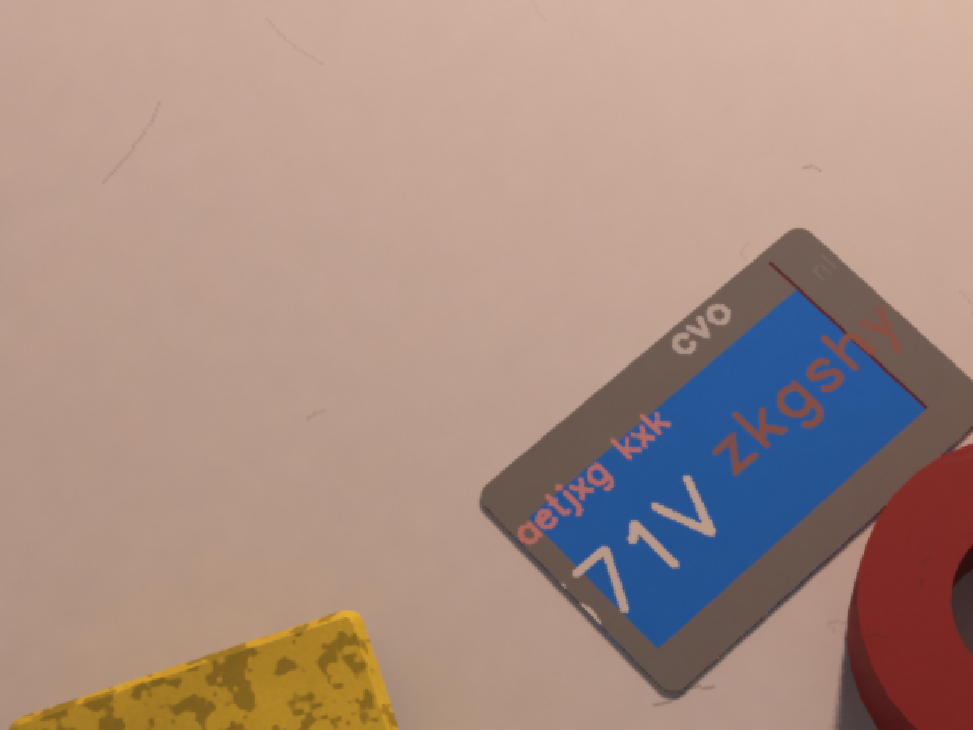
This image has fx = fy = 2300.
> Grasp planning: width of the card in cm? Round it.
Approximately 5 centimetres.
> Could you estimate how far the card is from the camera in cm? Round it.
Approximately 43 centimetres.
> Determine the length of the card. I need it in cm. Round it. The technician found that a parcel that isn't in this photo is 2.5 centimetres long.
Approximately 9 centimetres.
